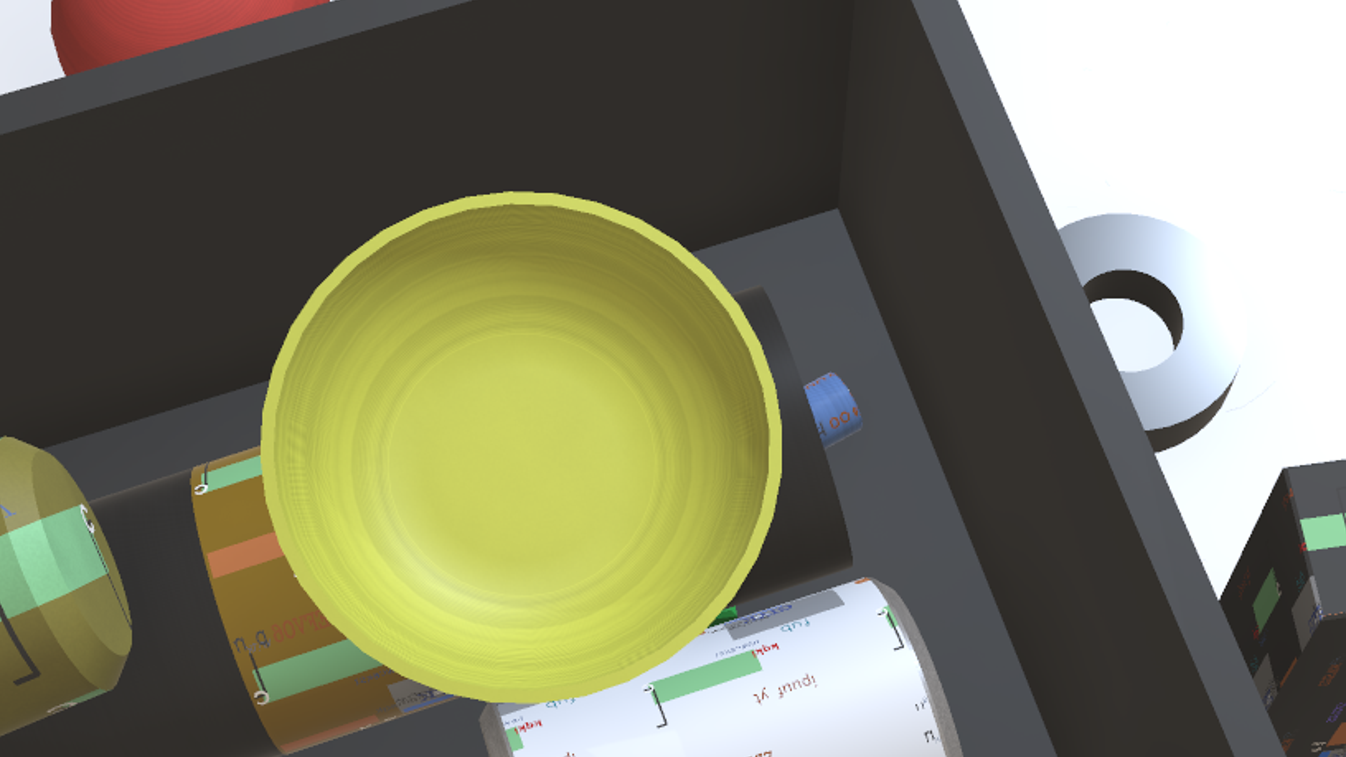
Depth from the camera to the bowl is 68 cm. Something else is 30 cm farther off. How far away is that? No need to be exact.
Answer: 98 cm
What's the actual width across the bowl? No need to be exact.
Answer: 12 cm
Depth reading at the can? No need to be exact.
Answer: 69 cm
